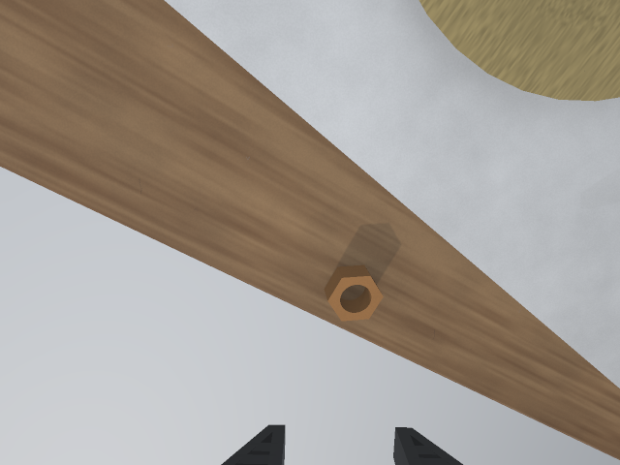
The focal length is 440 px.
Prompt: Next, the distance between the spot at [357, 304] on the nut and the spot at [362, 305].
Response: 0.4 cm.

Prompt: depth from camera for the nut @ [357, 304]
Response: 23.8 cm.

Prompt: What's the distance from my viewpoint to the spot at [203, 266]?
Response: 119.8 cm.

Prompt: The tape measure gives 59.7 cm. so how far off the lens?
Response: 59.7 cm.

